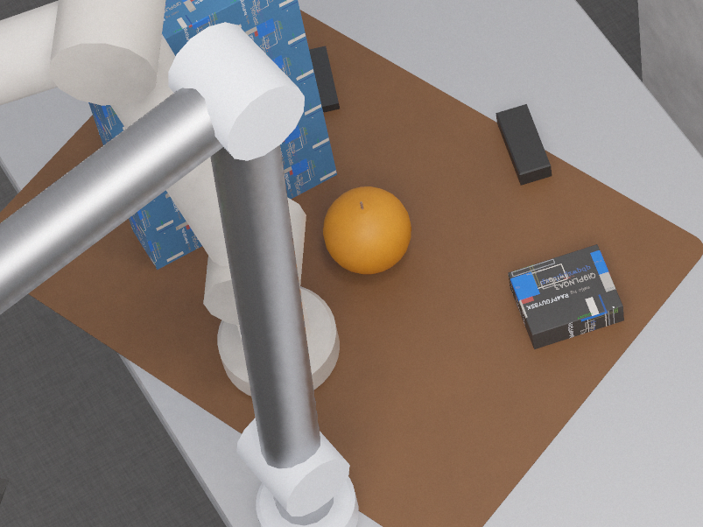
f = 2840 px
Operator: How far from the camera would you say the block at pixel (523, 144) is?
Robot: 2.72 m
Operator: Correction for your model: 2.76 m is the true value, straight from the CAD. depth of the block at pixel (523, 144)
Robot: 2.76 m
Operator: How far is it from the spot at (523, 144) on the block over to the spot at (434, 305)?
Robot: 0.19 m
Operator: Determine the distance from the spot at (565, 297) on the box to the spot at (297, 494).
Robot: 0.35 m
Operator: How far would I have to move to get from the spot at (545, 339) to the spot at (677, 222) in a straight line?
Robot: 0.18 m
